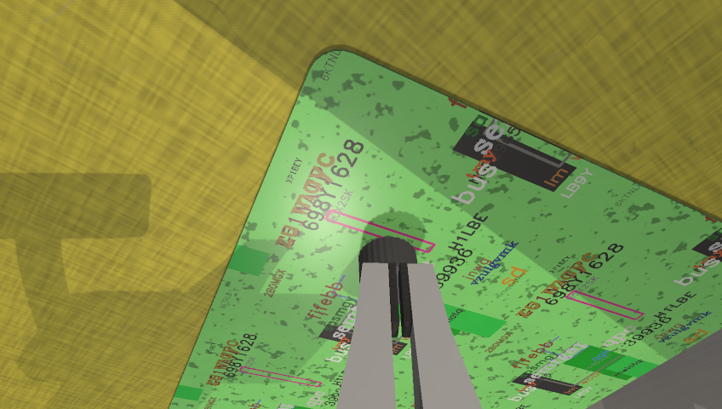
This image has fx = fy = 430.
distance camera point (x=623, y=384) about 37.6 cm
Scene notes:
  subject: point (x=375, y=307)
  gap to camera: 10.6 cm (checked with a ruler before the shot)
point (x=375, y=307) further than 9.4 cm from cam yes
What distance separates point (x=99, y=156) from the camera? about 20.9 cm
